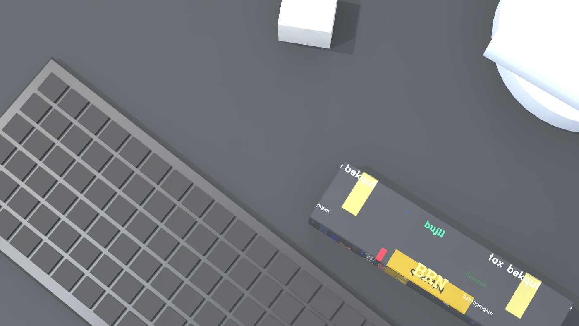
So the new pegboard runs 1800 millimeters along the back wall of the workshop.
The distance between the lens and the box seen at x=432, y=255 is 680 millimeters.
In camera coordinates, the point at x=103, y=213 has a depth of 709 millimeters.
